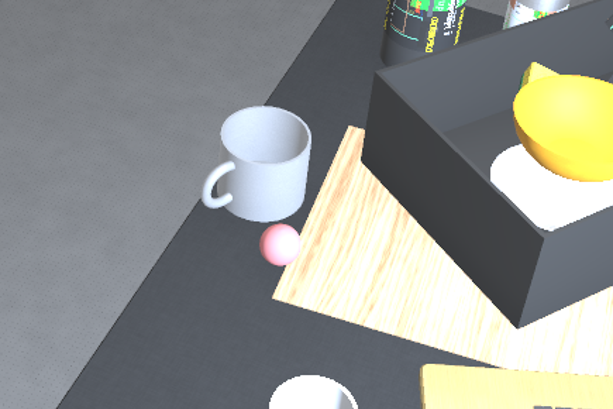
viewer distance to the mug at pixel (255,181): 1.2 m
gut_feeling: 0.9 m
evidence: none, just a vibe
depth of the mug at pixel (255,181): 1.2 m
